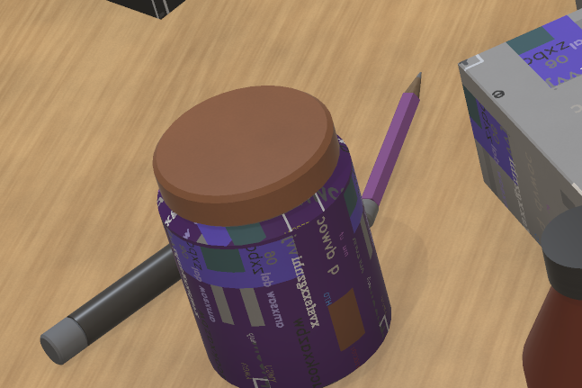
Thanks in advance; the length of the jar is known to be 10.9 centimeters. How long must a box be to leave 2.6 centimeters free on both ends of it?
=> 16.1 centimeters
